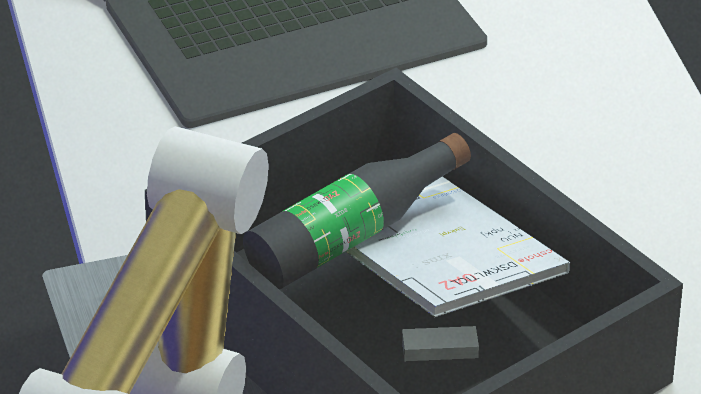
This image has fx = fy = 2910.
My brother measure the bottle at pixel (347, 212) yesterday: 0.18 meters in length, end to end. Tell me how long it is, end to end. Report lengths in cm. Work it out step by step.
True span = 18.0 cm (your figure)
Answer: 18.0 cm
